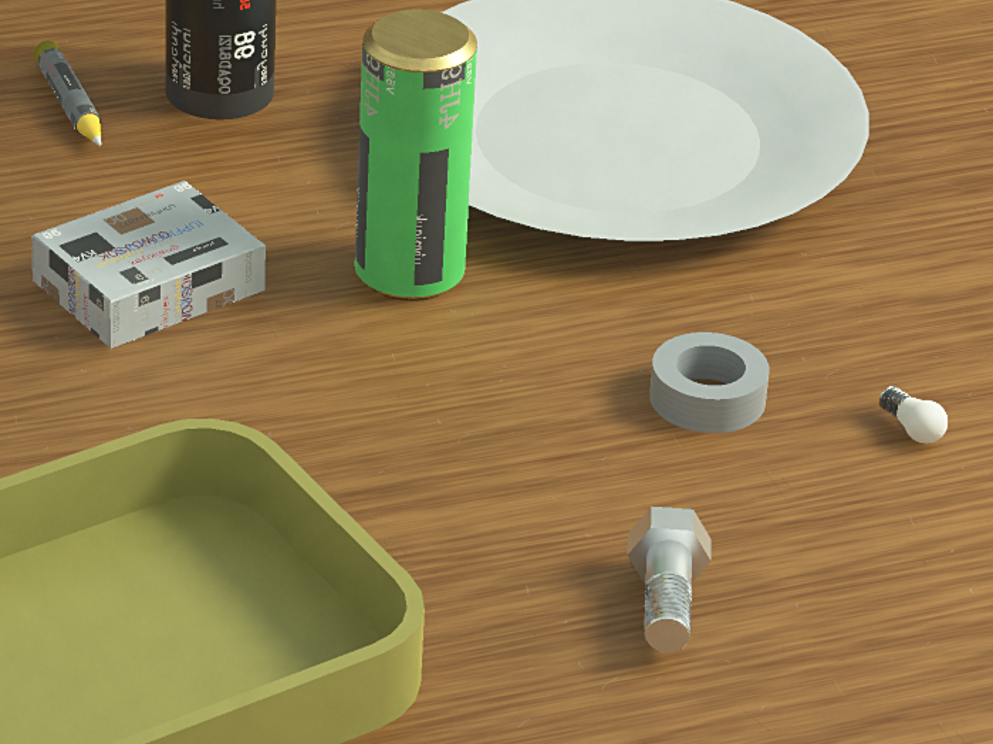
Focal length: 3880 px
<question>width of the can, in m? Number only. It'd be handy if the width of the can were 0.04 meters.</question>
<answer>0.05</answer>
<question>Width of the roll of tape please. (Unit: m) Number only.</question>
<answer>0.05</answer>
